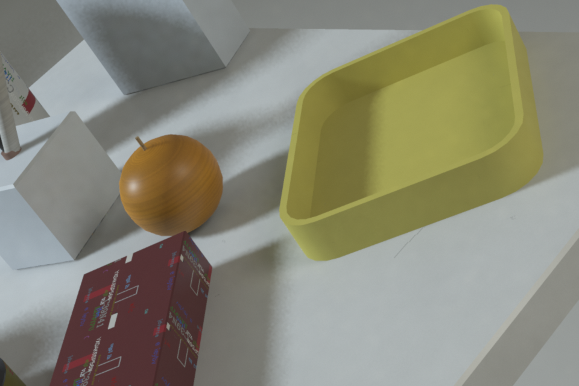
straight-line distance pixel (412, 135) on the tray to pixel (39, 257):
29 cm
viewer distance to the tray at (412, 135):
68 cm
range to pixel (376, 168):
67 cm
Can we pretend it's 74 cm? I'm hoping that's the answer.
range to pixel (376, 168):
67 cm
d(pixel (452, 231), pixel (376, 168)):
10 cm
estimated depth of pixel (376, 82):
75 cm
